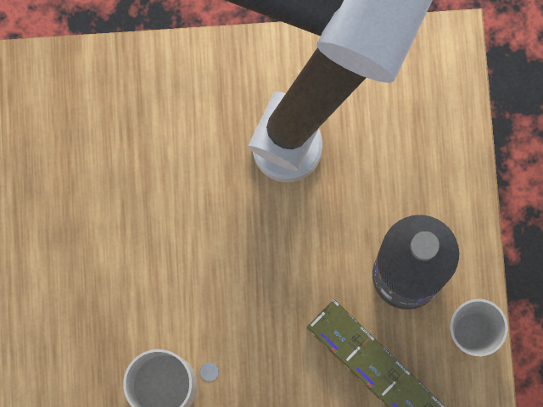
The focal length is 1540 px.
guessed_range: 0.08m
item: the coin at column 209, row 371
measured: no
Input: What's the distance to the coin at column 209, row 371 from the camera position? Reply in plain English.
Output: The camera is separated from the coin at column 209, row 371 by 1.94m.
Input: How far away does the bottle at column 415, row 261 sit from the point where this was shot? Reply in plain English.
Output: Seen from the camera, the bottle at column 415, row 261 lies at a depth of 1.67m.
